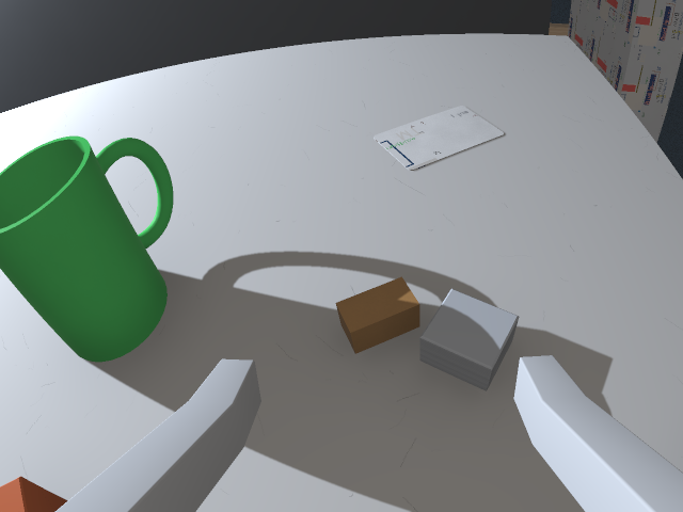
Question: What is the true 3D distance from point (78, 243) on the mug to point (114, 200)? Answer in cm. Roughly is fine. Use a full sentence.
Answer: As the crow flies, point (78, 243) on the mug to point (114, 200) is 3 cm.

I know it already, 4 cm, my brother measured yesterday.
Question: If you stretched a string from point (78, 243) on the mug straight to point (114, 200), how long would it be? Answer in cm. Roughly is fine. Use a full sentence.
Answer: The 3D distance between point (78, 243) on the mug and point (114, 200) comes to 4 cm.

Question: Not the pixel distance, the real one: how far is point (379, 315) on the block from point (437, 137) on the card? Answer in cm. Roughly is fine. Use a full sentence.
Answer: A string stretched from point (379, 315) on the block to point (437, 137) on the card would measure 20 cm.

